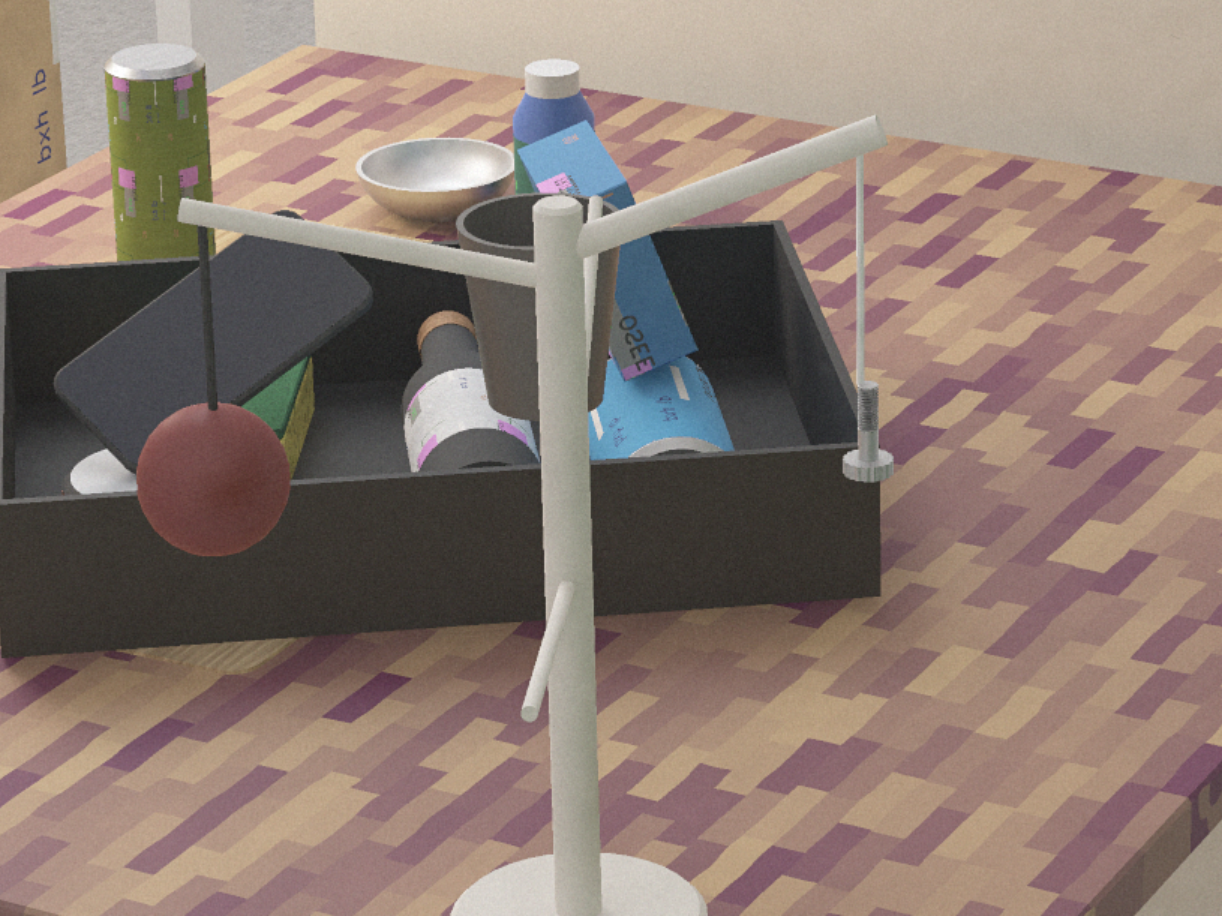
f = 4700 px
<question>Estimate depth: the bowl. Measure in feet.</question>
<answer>8.8 feet.</answer>
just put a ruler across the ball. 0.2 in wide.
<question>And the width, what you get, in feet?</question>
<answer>Roughly 0.2 feet. The 0.2 in figure must have the wrong number or unit.</answer>
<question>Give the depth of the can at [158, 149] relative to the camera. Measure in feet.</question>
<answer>8.1 feet.</answer>
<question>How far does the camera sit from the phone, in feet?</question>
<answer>7.3 feet.</answer>
